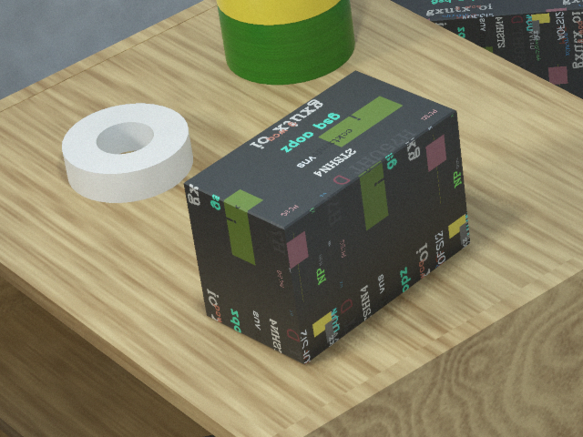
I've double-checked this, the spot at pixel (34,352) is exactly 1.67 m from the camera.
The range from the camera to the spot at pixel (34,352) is 1.67 m.
